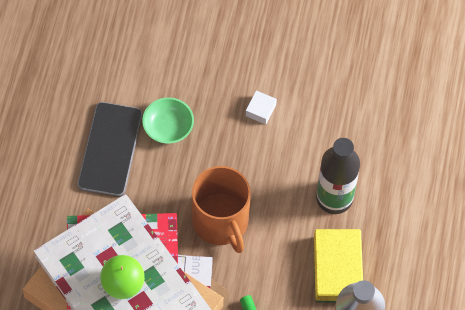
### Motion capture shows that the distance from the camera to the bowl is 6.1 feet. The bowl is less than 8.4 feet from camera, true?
yes

